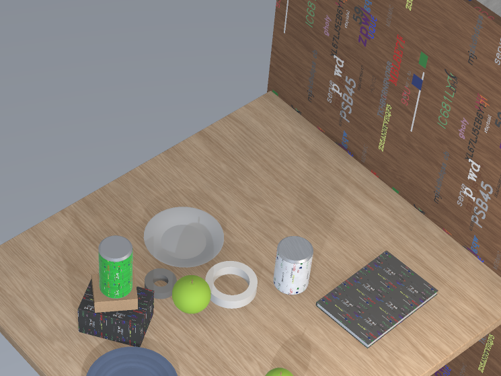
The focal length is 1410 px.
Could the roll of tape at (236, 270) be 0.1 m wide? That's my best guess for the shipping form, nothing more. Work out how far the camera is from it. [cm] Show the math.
Actual span ≈ 10.0 cm
Edge pixels: (208, 284), (257, 284)
Span in pixels = 257 - 208 = 49 px
Distance from the camera = focal length · actual span / span in pixels = 1410 · 10.0 / 49 = 287.8 cm
